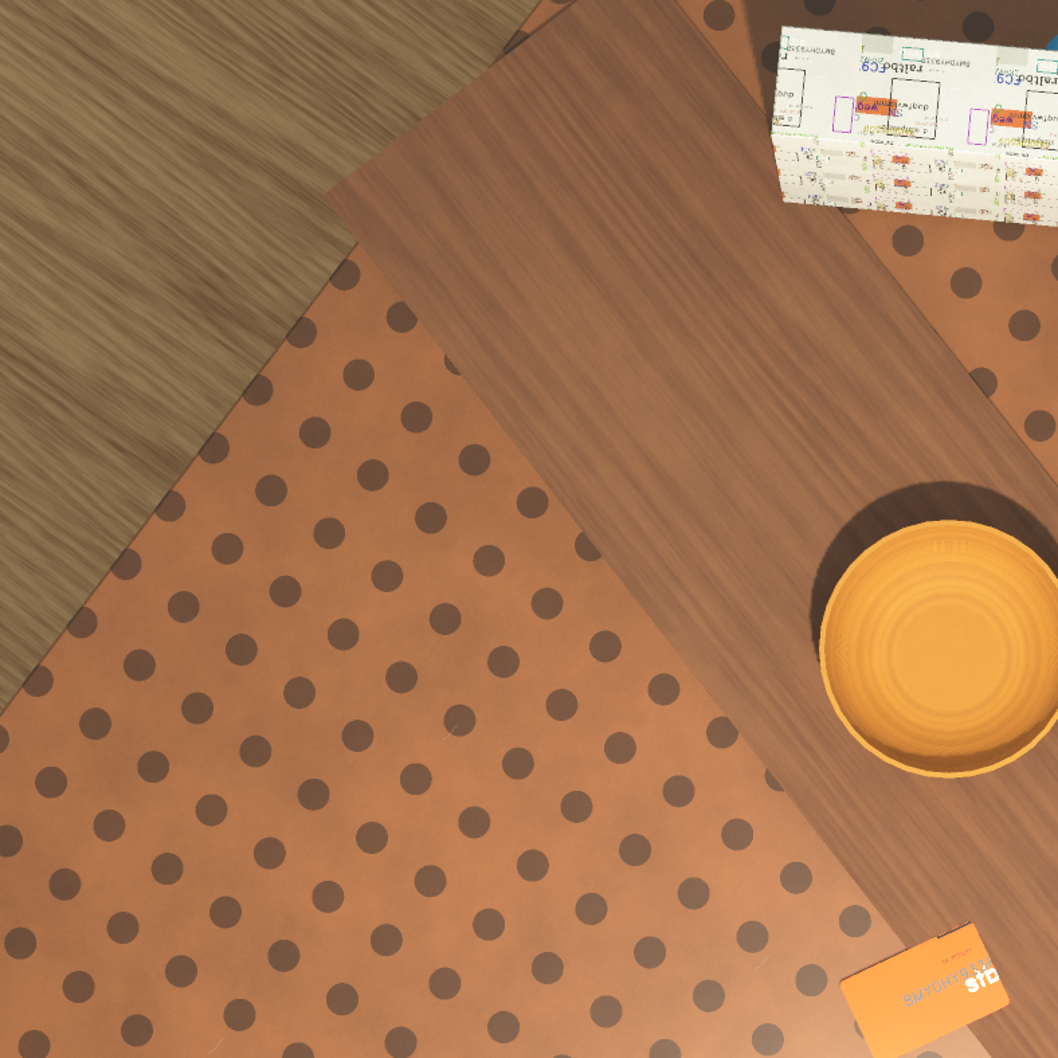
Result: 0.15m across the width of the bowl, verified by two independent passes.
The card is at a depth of 3.46m.
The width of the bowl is 0.15m.
